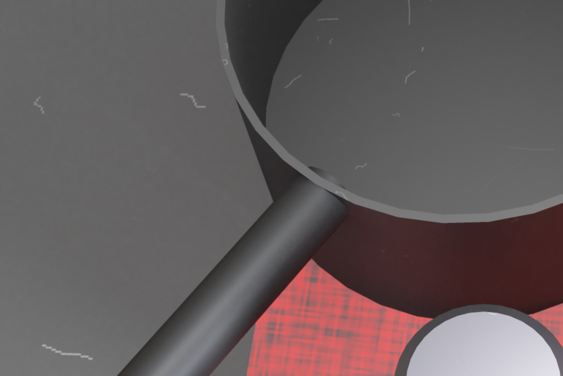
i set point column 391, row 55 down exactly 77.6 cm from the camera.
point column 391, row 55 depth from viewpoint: 77.6 cm.
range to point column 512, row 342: 58.2 cm.
